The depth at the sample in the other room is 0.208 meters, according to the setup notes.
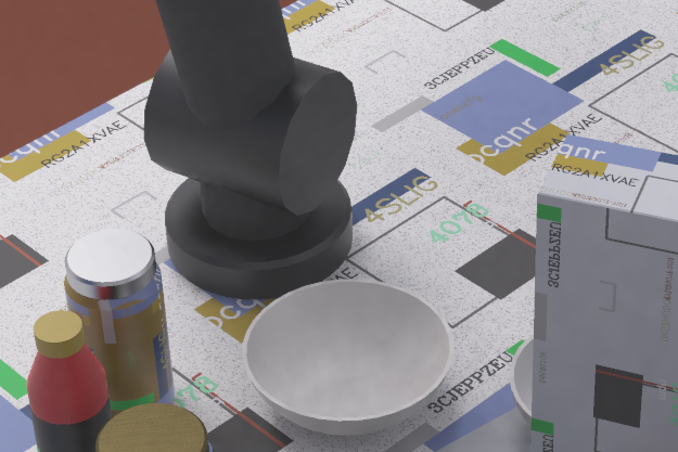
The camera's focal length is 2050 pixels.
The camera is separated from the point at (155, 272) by 1.344 meters.
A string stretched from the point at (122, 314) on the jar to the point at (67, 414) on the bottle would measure 0.087 meters.
